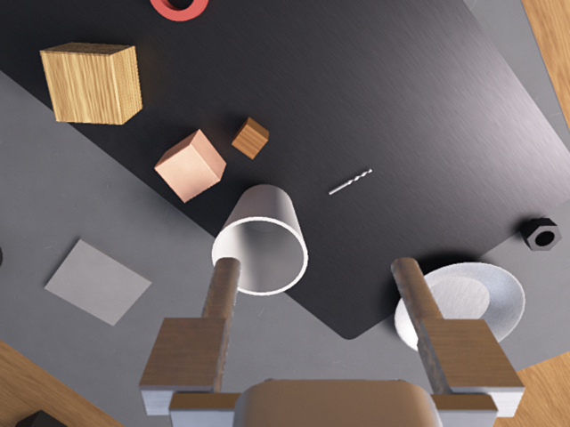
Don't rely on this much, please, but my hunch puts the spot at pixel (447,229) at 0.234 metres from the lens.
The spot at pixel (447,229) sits 0.453 metres from the camera.
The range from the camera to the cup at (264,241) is 0.44 metres.
